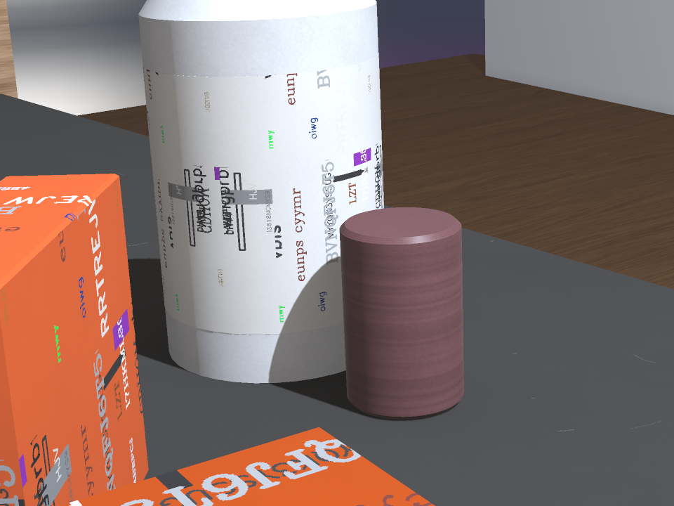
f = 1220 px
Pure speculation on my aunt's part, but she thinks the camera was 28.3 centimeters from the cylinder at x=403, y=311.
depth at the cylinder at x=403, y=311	31.3 centimeters.
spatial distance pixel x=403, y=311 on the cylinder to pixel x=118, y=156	37.5 centimeters.
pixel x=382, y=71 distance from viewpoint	602.3 centimeters.
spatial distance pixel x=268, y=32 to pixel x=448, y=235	7.2 centimeters.
